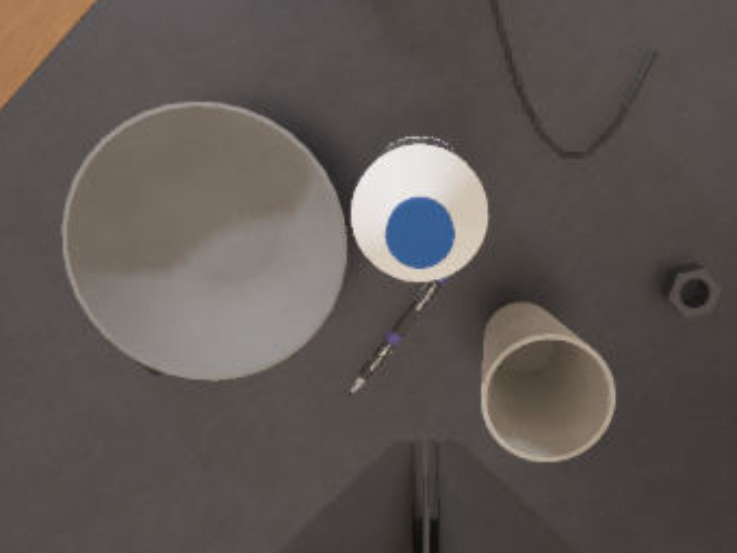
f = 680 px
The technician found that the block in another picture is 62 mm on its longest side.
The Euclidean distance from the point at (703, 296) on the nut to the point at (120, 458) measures 435 mm.
